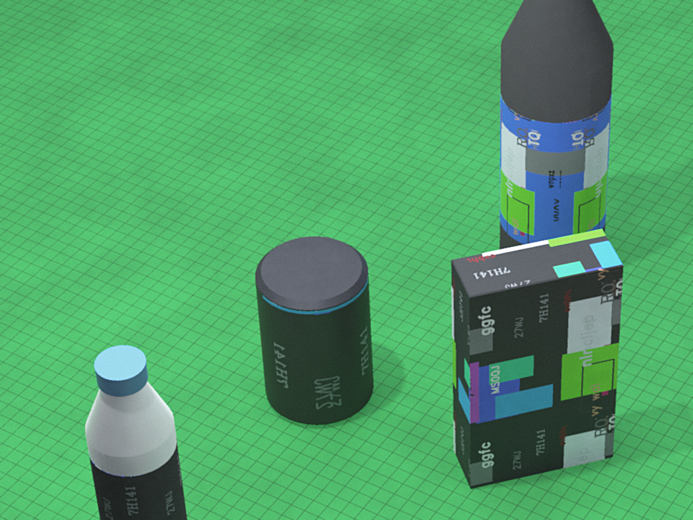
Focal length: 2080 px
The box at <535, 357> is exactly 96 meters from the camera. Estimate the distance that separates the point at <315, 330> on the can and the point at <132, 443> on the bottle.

The distance is about 0.17 meters.

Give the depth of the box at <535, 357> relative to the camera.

96 meters can't be right. It looks like about 1.28 meters.

